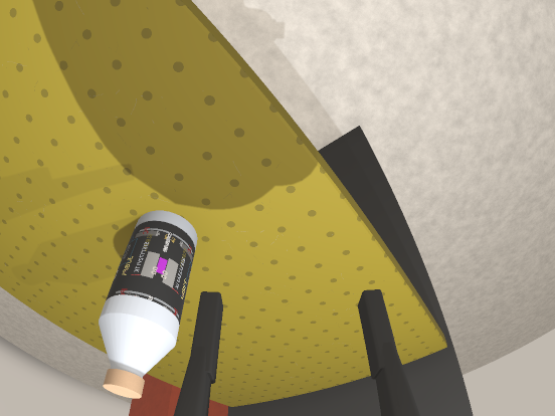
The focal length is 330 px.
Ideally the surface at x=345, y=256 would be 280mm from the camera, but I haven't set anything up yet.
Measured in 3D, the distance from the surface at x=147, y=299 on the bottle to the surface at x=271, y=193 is 141mm.
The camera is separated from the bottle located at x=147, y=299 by 228mm.
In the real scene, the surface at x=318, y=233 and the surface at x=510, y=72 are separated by 1349mm, point to point.
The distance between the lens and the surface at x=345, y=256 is 349mm.
